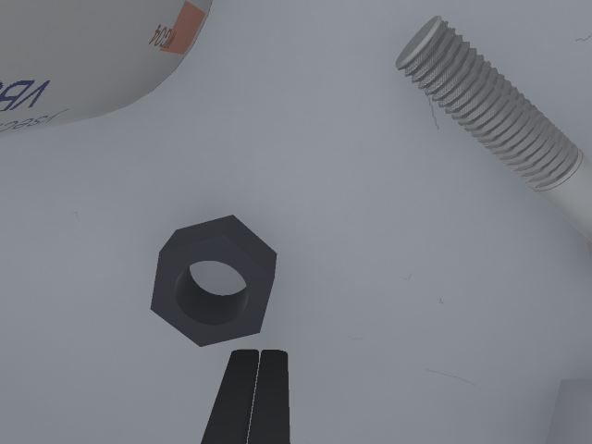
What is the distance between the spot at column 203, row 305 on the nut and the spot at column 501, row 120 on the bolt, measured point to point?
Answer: 7.8 cm
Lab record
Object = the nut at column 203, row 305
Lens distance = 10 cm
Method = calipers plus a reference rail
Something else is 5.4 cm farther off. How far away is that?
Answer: 15.4 cm
